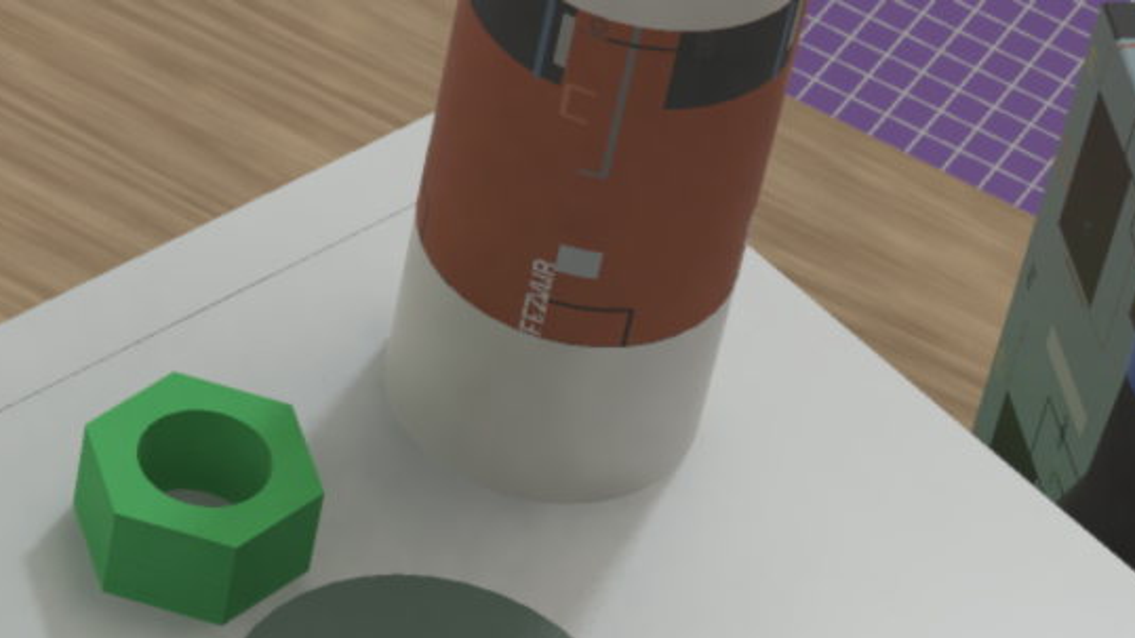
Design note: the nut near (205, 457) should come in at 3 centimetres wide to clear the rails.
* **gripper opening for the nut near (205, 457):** 4 centimetres.
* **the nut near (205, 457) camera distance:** 109 centimetres.
